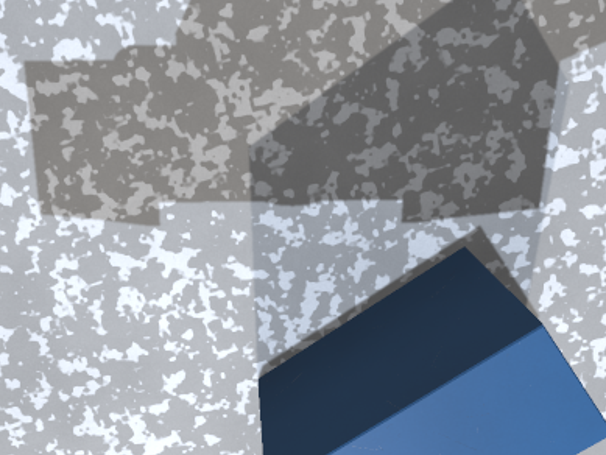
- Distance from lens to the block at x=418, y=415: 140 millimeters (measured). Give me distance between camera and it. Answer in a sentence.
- I'll go with the given 140 millimeters.
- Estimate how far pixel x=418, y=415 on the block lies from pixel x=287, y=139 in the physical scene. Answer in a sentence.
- It comes to 73 millimeters.
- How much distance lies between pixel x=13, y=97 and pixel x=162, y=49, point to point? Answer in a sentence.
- I get 40 millimeters.
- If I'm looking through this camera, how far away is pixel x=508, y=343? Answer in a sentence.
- The camera is 137 millimeters from pixel x=508, y=343.
